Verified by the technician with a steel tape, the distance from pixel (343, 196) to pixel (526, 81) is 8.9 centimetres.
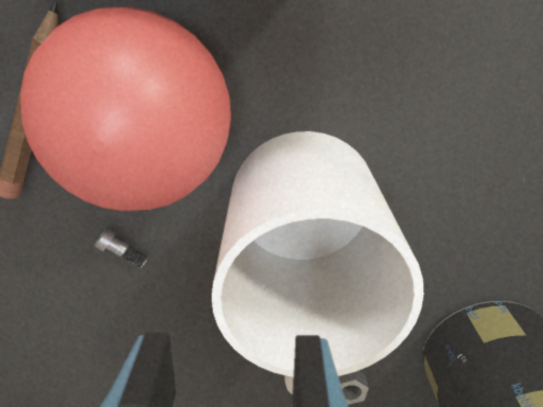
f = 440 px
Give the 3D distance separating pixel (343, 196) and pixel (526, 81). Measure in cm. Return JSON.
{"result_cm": 8.9}
